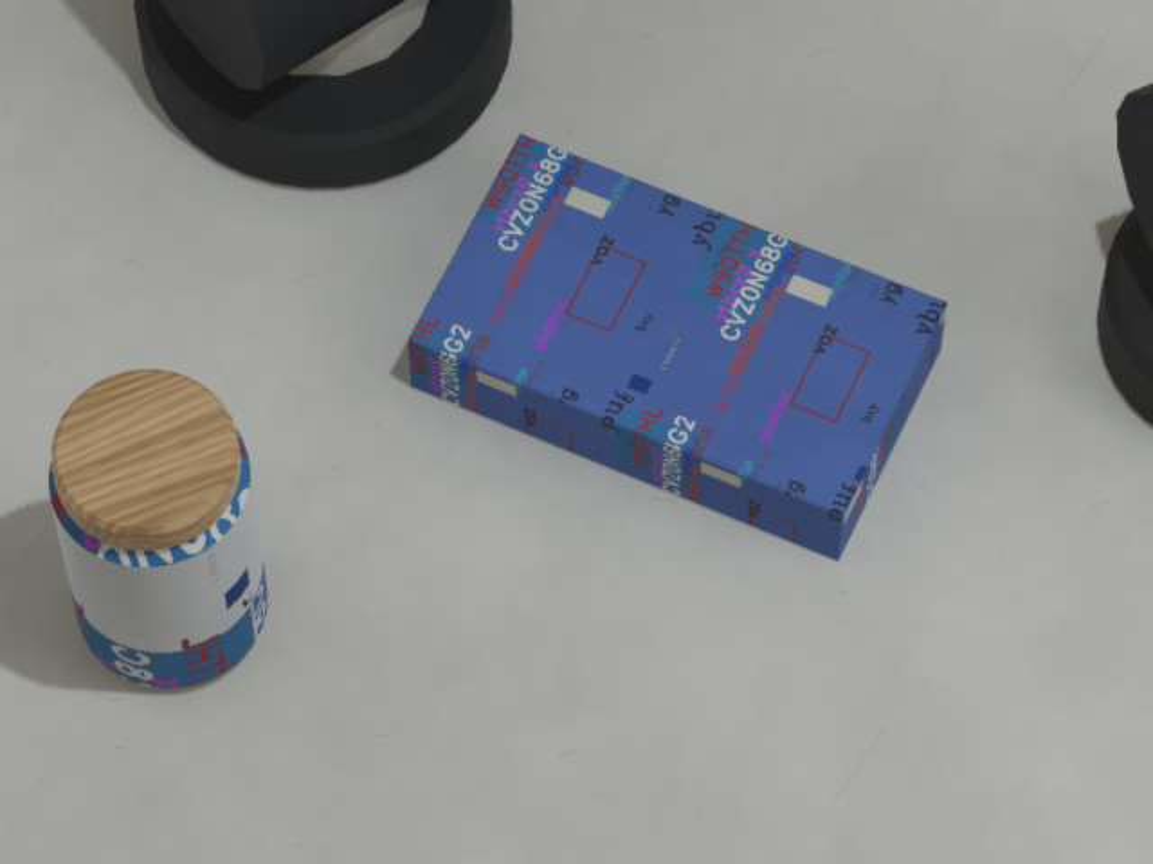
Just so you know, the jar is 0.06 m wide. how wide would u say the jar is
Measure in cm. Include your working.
True span = 6.0 cm (as stated)
Answer: 6.0 cm
